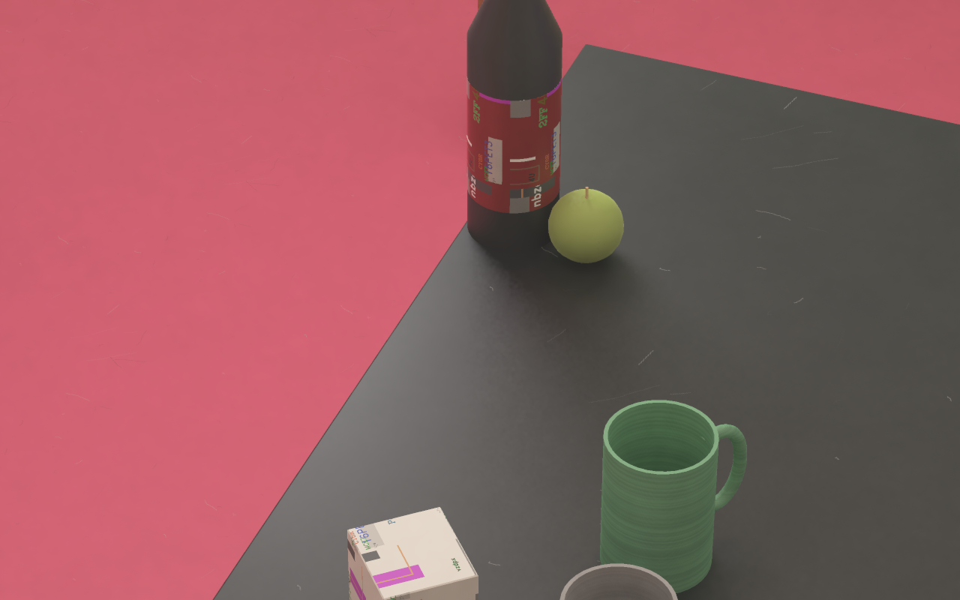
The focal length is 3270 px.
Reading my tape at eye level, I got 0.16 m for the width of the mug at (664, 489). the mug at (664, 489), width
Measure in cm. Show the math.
Physical size = 16.0 cm (as stated)
Answer: 16.0 cm
